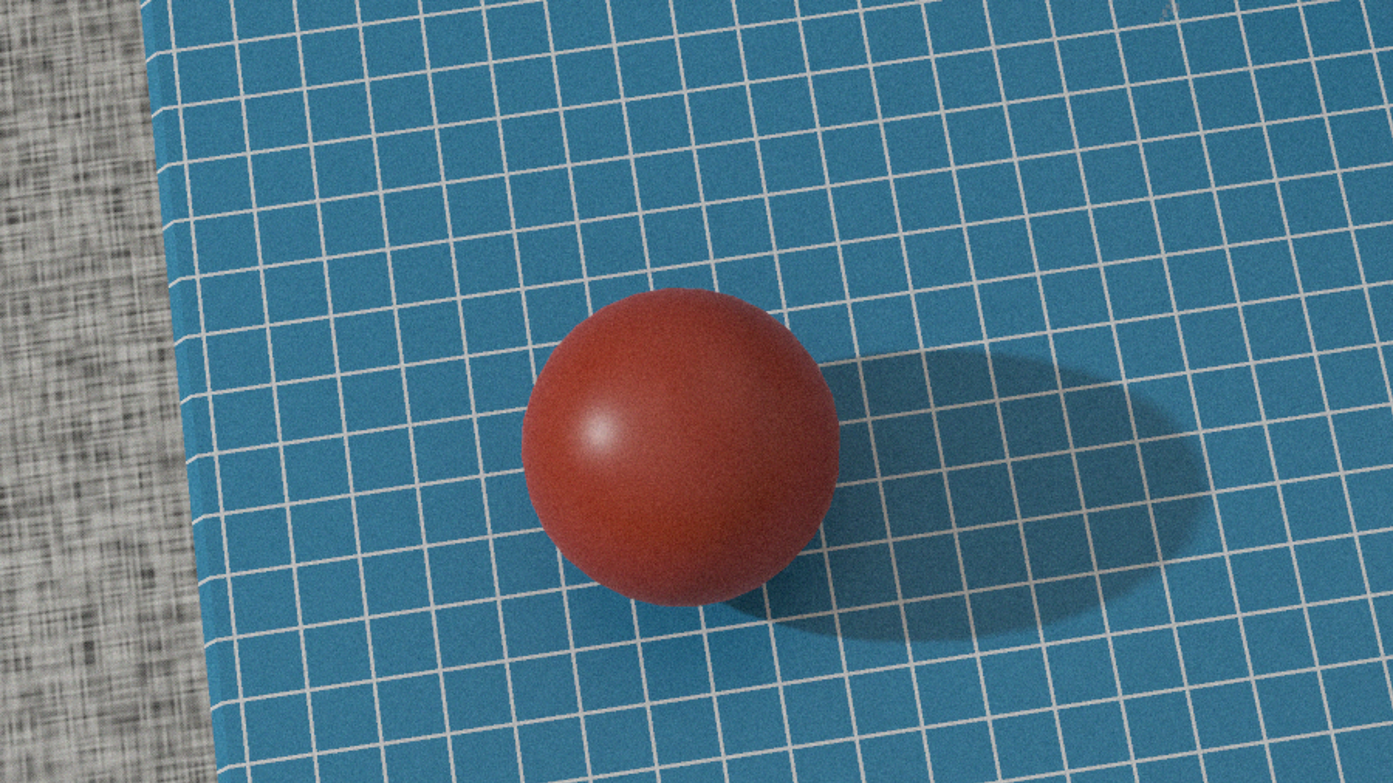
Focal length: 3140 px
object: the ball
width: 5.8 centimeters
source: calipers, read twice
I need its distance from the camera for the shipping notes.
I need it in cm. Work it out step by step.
Real span = 5.8 cm (given)
Edges: (522, 447), (838, 447)
Span in pixels = 838 - 522 = 316 px
Depth = focal length * real span / span in pixels = 3140 * 5.8 / 316 = 57.6 cm
